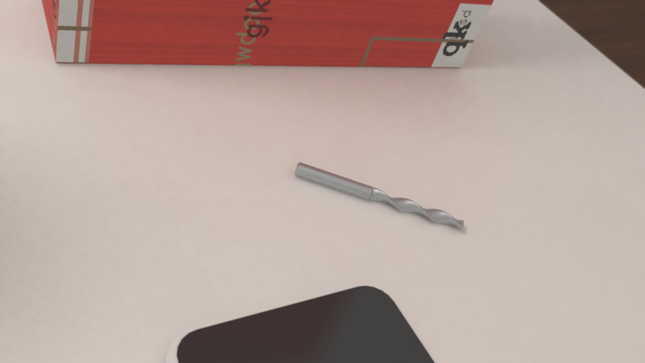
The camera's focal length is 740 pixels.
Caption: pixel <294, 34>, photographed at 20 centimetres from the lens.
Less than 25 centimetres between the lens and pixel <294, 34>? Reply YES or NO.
YES
